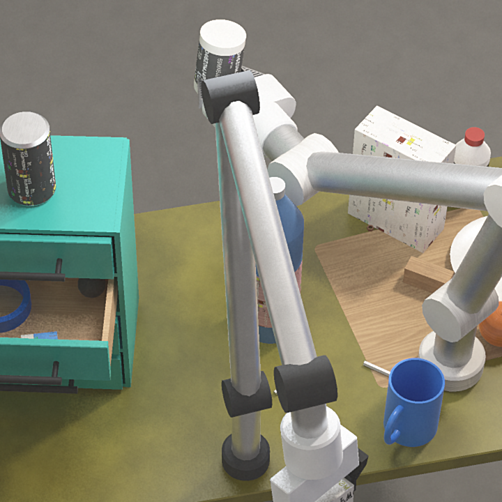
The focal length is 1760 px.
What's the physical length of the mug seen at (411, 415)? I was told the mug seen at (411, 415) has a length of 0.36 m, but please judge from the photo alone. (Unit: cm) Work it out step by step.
Depth ≈ 251.7 cm
Edges: (408, 446), (419, 358)
Span in the image = √((419 - 408)² + (446 - 358)²) = 89 px
Real span = depth × span in the image / focal length = 251.7 × 89 / 1760 = 12.7 cm
